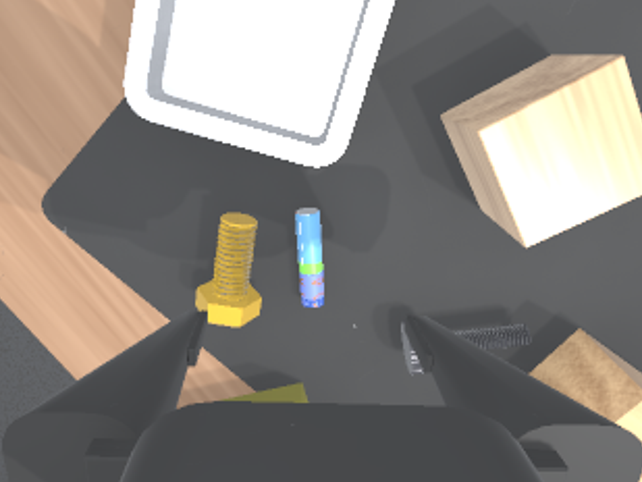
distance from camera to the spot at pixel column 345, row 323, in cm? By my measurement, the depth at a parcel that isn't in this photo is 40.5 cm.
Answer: 23.2 centimetres.
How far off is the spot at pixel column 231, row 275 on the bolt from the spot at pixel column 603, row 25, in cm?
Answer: 17 centimetres.
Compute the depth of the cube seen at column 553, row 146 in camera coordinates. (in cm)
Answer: 16 centimetres.
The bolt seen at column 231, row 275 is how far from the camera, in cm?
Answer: 20 centimetres.
